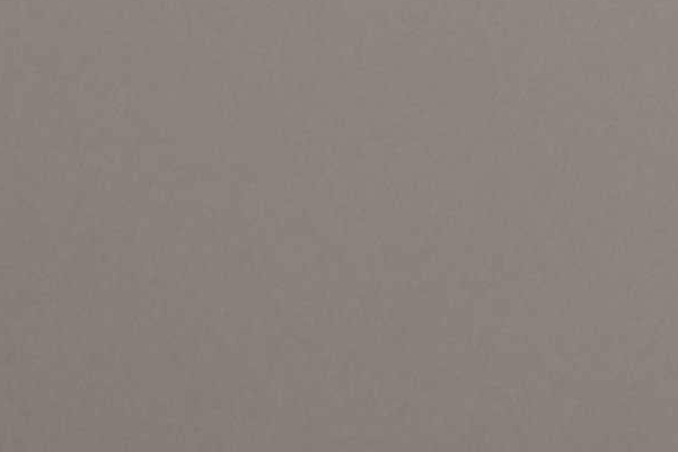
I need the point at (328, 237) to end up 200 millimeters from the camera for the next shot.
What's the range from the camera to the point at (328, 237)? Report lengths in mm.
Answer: 245
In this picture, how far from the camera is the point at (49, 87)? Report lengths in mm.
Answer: 250
